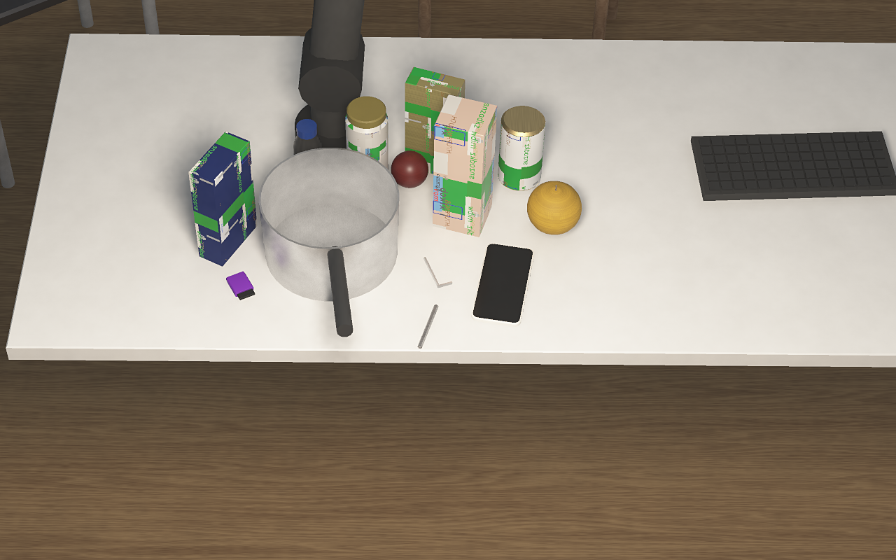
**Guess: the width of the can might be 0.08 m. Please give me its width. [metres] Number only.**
0.06

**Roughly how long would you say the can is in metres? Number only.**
0.13

